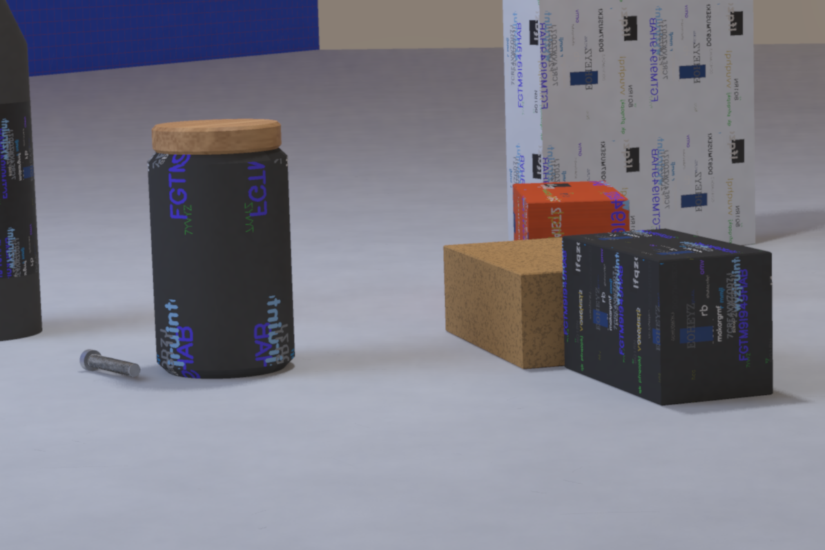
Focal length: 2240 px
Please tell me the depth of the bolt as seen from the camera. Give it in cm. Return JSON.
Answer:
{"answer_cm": 127.8}
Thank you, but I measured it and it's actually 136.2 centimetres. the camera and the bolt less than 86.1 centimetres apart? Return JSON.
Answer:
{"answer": false}
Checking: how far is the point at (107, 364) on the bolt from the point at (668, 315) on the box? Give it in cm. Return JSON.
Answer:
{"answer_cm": 35.7}
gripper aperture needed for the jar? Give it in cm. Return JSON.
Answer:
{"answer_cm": 8.4}
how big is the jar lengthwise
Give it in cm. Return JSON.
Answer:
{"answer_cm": 15.5}
